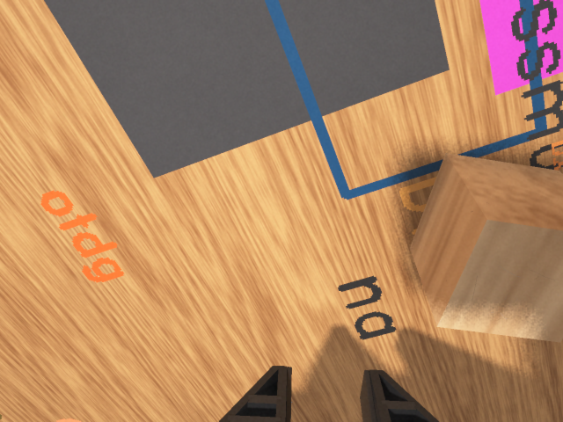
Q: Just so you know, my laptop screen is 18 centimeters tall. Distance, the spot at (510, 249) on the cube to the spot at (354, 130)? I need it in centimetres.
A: 4.8 centimeters.
